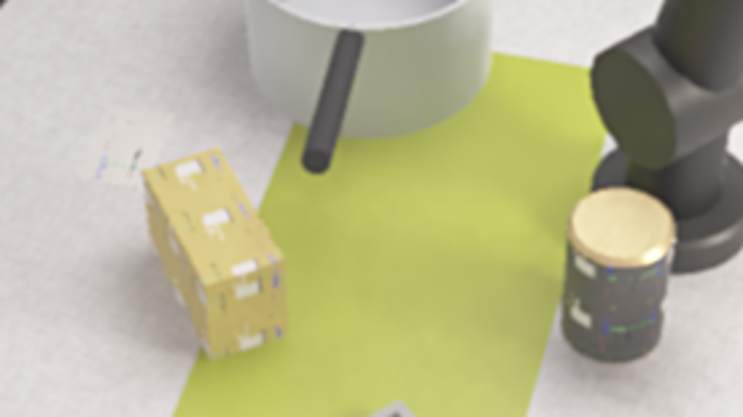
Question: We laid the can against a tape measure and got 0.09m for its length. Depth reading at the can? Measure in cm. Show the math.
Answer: Actual size ≈ 9.0 cm, as given
Edge pixels: (605, 361), (625, 192)
Apparent size = √((625 - 605)² + (361 - 192)²) = 170 px
Focal length ≈ 2410 px
Distance = focal length · actual size / apparent size = 2410 · 9.0 / 170 = 127.6 cm
